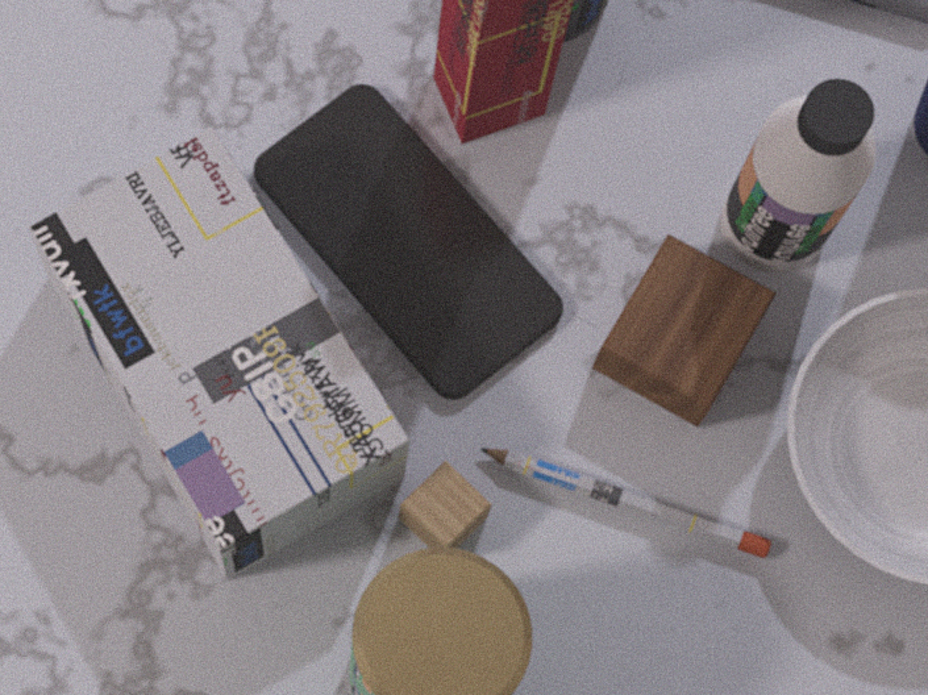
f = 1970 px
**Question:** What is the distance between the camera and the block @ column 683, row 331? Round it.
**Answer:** 0.91 metres

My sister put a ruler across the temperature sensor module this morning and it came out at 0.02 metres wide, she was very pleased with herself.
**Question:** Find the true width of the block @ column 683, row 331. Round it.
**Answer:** 0.06 metres

